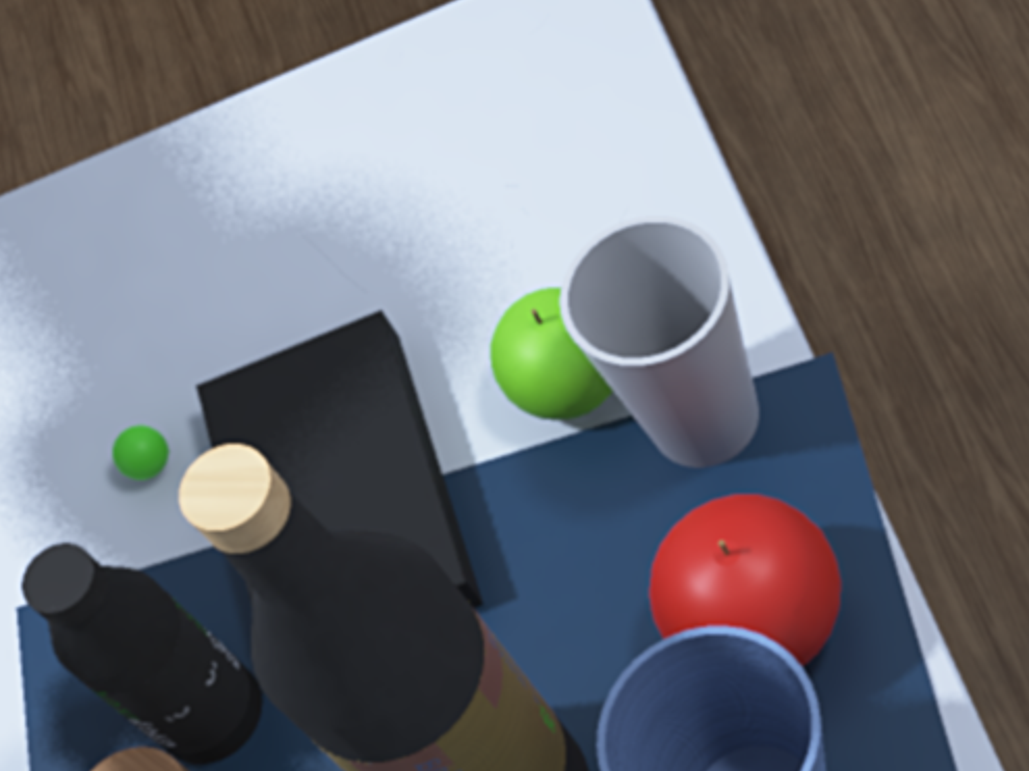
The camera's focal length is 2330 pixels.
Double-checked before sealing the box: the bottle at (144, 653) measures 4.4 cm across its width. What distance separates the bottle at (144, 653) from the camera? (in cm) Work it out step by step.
Physical size ≈ 4.4 cm (given)
Edges: (98, 694), (180, 607)
Apparent size = √((180 - 98)² + (694 - 607)²) = 120 px
Depth = focal length · physical size / apparent size = 2330 · 4.4 / 120 = 85.4 cm
